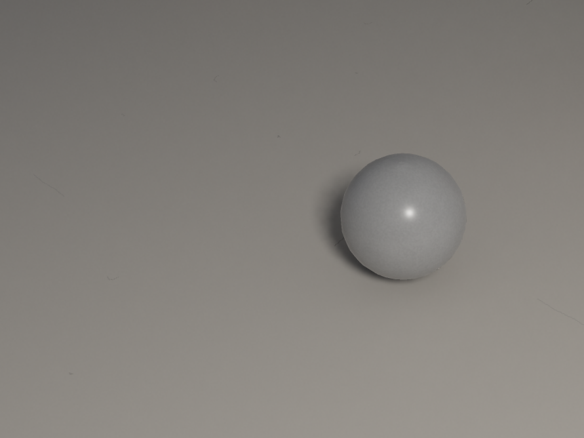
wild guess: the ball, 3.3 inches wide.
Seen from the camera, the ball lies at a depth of 15.3 inches.
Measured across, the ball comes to 1.6 inches.
